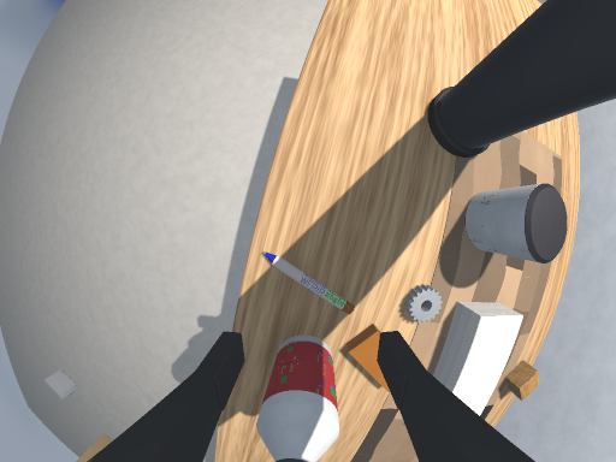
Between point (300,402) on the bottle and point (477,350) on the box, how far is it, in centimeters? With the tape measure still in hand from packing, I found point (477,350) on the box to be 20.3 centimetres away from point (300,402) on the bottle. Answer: 20.3 centimetres
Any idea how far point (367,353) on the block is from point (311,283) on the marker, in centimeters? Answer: 10.3 centimetres
